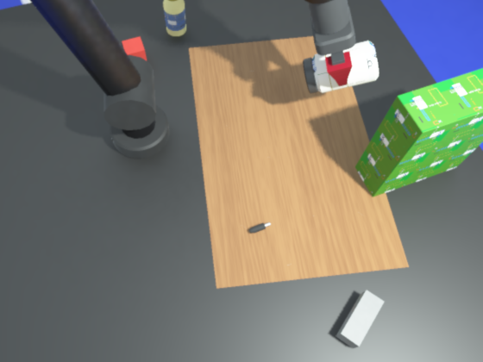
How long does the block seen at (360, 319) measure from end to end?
about 82 mm
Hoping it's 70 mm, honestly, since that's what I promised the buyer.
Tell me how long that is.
about 82 mm
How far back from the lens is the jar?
about 686 mm
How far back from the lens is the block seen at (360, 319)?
about 646 mm
